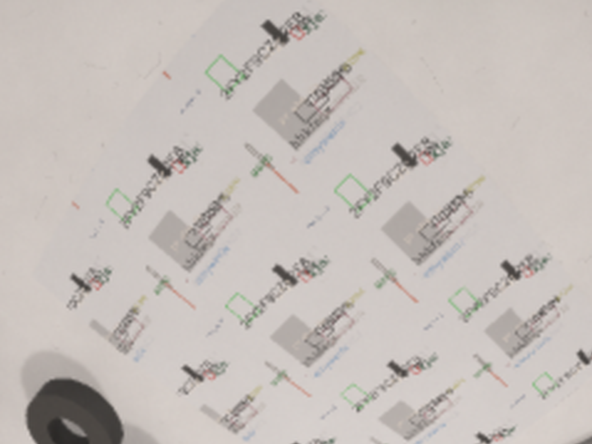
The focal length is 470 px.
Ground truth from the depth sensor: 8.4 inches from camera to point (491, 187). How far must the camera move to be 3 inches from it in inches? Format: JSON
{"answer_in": 5.4}
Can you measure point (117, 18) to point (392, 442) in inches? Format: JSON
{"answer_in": 11.2}
